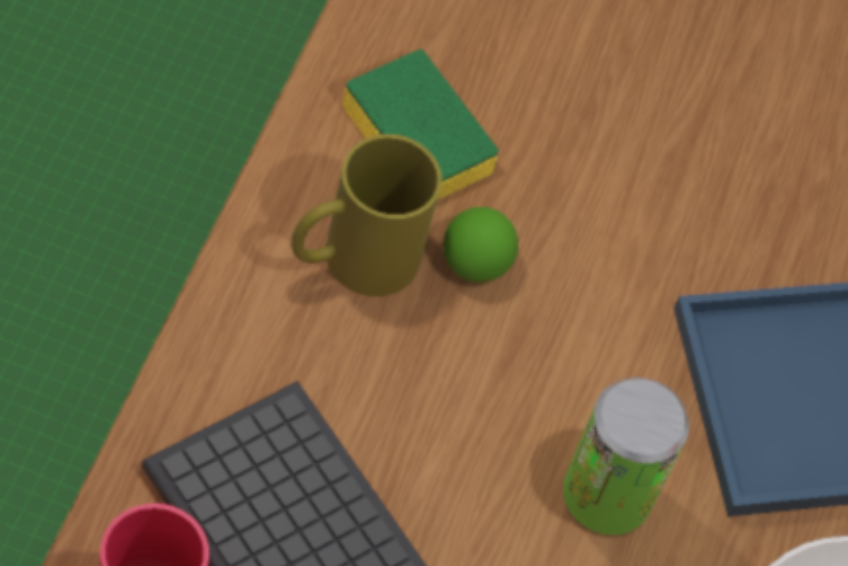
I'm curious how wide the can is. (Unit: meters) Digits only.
0.06
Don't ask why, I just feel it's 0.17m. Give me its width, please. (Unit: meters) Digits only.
0.06
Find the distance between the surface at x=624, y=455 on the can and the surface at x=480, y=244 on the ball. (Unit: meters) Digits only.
0.23
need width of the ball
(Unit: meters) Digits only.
0.05
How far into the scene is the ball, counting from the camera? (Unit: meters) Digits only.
1.88
